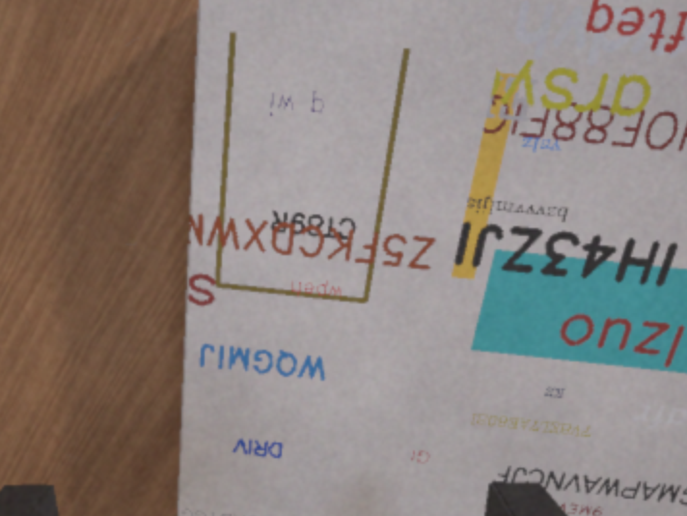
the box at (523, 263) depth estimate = 6.5 inches
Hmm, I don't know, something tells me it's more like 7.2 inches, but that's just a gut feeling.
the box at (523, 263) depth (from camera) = 6.5 inches
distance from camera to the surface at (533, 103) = 6.1 inches
